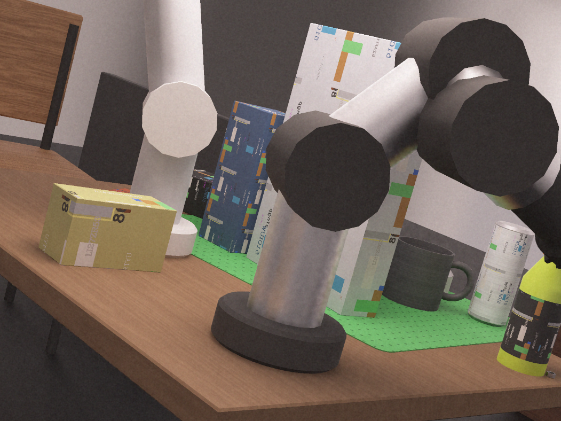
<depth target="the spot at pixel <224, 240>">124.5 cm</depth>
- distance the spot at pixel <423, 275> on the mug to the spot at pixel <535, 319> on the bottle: 19.9 cm
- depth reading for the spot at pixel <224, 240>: 124.5 cm
